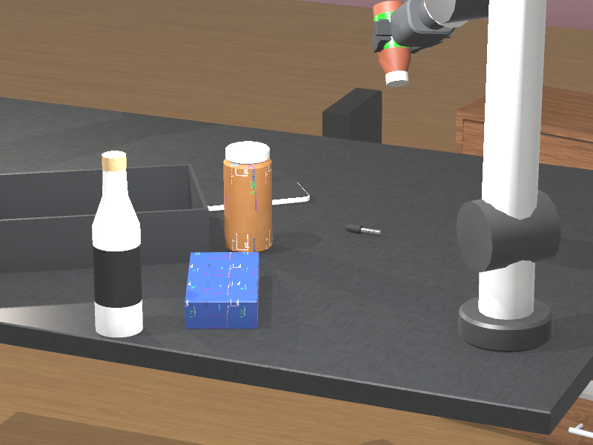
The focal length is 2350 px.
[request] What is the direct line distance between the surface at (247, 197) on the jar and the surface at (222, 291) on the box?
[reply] 0.8 feet
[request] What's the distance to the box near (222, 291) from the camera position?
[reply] 9.8 feet
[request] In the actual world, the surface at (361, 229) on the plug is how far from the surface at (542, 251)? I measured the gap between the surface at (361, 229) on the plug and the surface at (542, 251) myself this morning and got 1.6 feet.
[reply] 1.6 feet
